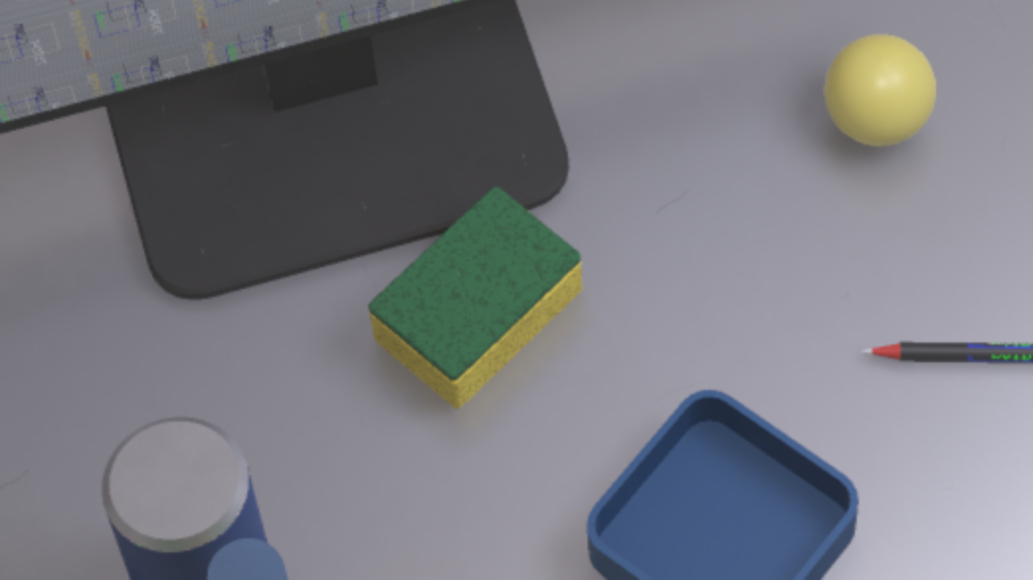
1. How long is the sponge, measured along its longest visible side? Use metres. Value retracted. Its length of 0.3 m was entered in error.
about 0.1 m
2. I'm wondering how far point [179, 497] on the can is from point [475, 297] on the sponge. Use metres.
about 0.2 m
